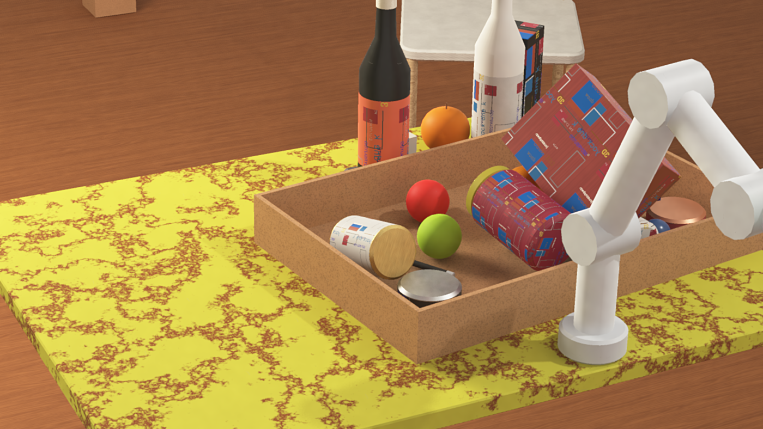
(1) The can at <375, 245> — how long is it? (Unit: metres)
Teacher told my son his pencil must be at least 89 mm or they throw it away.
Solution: 0.12 m
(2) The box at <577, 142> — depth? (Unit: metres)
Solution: 2.5 m
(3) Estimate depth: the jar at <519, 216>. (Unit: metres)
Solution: 2.42 m
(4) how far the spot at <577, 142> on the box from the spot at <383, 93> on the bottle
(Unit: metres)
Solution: 0.33 m
